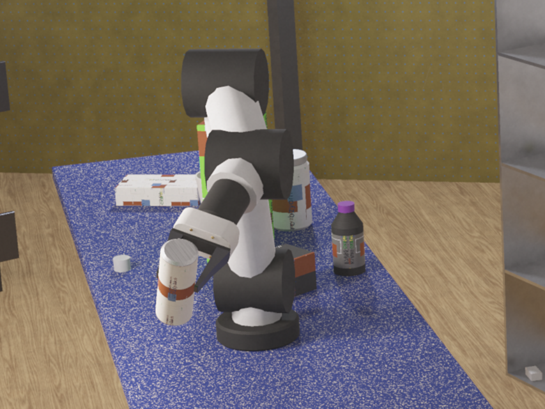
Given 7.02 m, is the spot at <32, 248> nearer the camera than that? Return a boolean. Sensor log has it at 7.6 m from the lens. False
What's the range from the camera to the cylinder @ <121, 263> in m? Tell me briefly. It's 4.85 m away.
